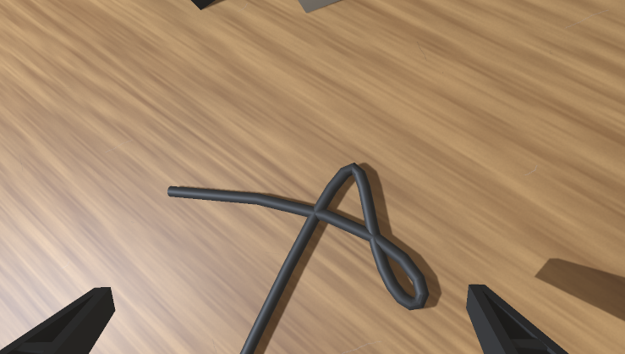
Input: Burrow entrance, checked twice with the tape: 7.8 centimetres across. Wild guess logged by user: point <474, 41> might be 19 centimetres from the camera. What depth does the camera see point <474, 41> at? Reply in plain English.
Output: Relative to the camera, point <474, 41> sits at a depth of 21.1 centimetres.
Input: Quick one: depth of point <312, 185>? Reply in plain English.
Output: Point <312, 185> has a depth from the camera of 22.3 centimetres.
